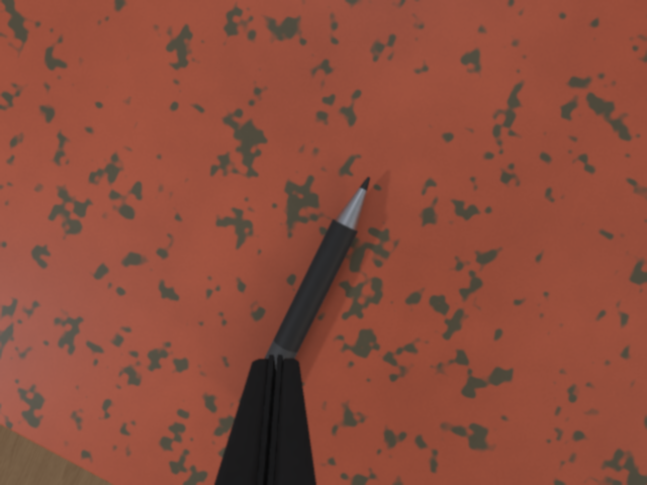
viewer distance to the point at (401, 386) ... 19.6 centimetres.
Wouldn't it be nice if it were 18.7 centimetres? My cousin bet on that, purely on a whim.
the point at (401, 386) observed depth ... 19.6 centimetres.
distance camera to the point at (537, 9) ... 18.3 centimetres.
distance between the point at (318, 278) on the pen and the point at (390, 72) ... 8.3 centimetres.
